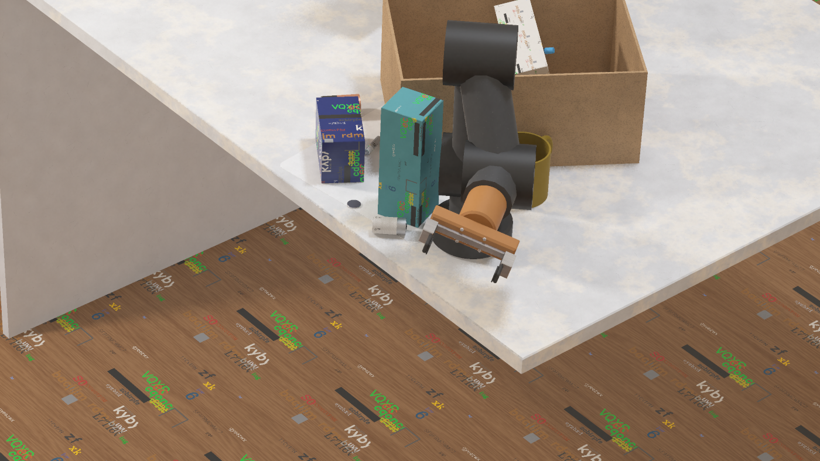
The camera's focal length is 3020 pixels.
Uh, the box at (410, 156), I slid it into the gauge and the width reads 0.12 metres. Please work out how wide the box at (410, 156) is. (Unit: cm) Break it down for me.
Physical span = 12.0 cm (given)
So the width is 12.0 cm.
